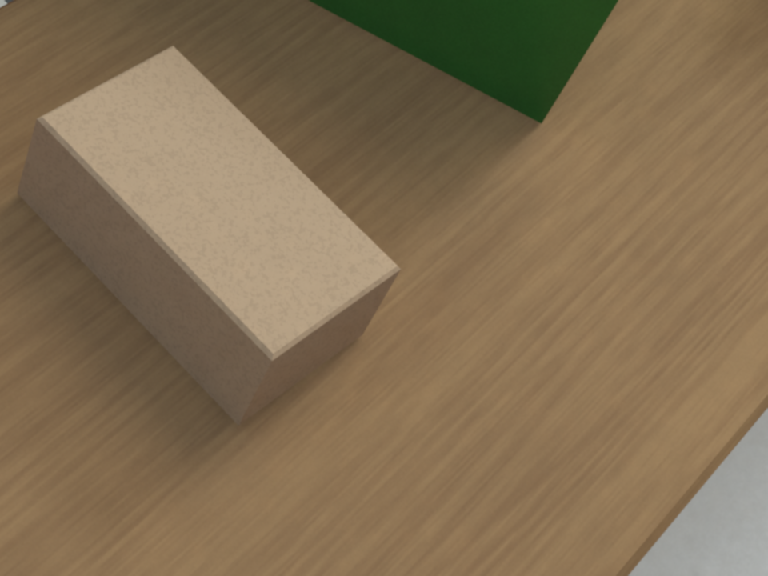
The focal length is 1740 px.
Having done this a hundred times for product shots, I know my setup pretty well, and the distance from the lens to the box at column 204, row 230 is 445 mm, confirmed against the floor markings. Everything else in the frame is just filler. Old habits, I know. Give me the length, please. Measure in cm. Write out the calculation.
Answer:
Depth = 44.5 cm, as given
Opposite edges: (80, 96), (329, 358)
Apparent size = √((329 − 80)² + (358 − 96)²) = 361 px
Actual size = depth × apparent size ÷ focal length = 44.5 × 361 ÷ 1740 = 9.2 cm
